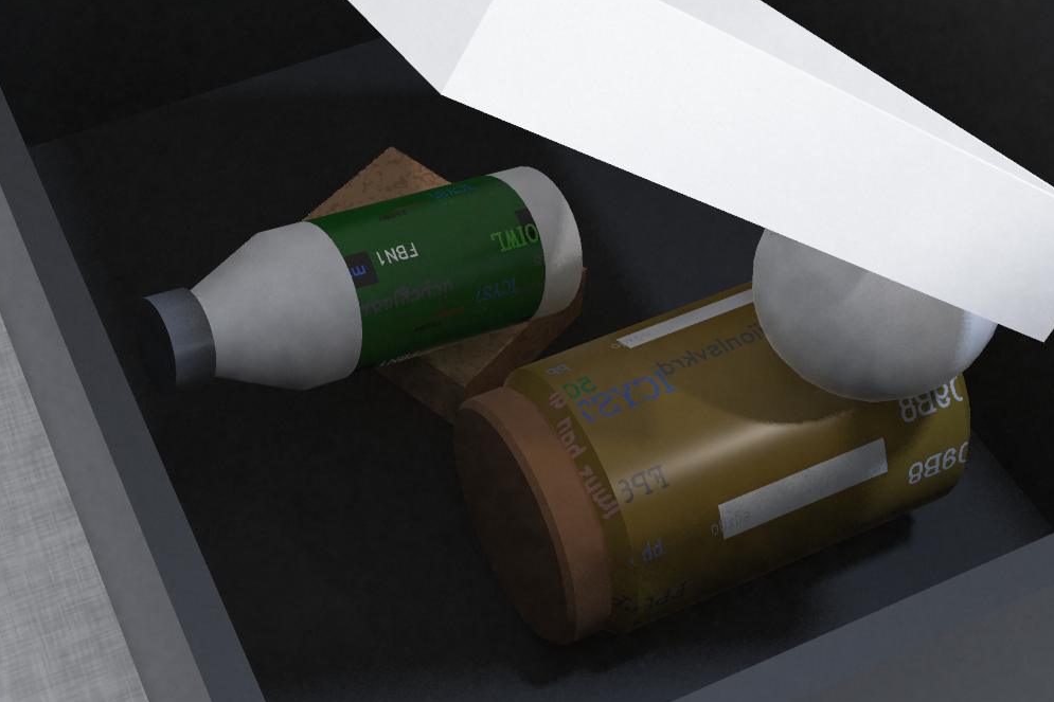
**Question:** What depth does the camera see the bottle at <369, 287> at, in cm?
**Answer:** About 48.6 cm

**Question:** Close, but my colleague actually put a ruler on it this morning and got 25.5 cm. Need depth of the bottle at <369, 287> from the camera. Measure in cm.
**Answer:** 25.5 cm

